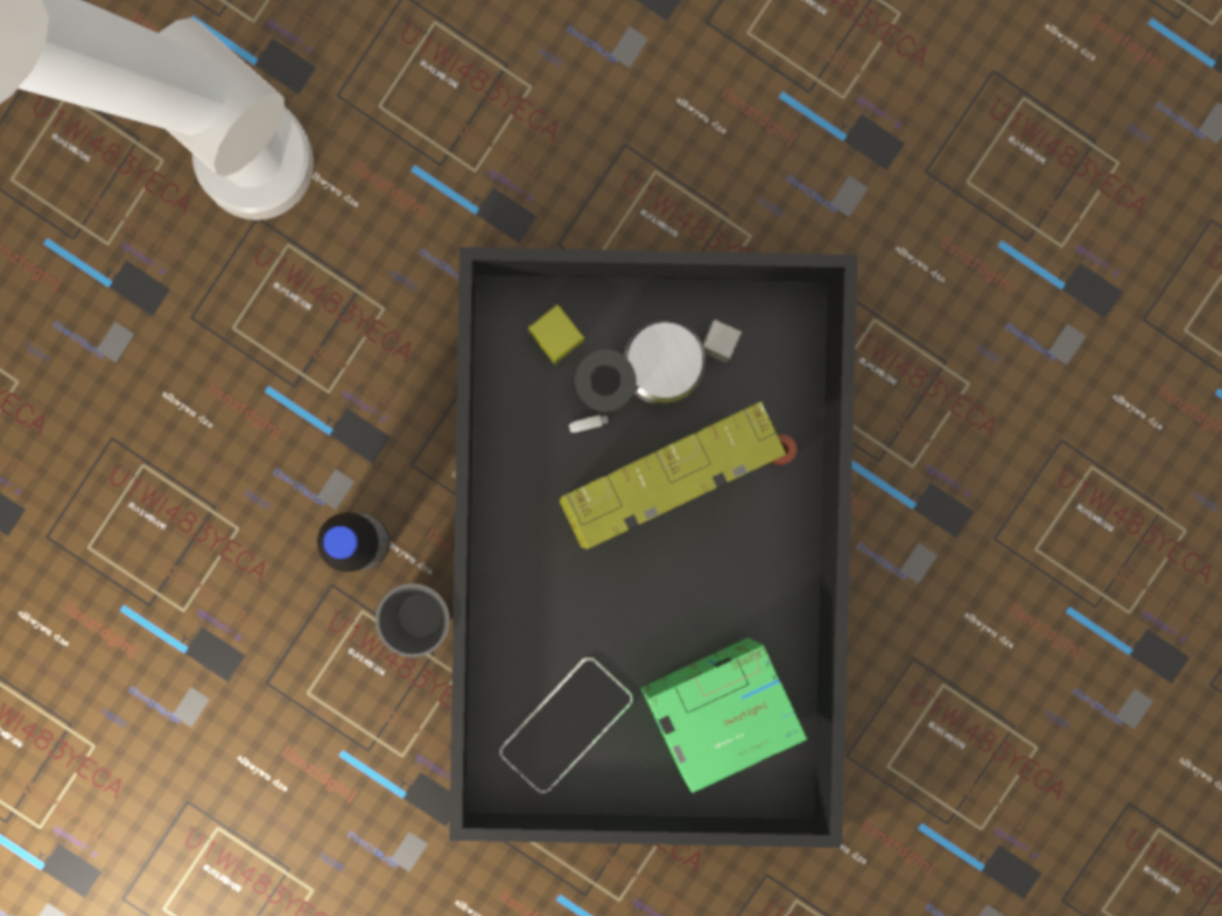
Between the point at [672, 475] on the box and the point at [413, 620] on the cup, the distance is 340 millimetres.
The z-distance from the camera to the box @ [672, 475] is 1139 millimetres.
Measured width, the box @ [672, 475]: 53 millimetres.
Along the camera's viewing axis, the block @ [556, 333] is 1259 millimetres out.
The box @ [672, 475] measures 53 millimetres across.
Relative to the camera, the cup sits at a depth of 1295 millimetres.
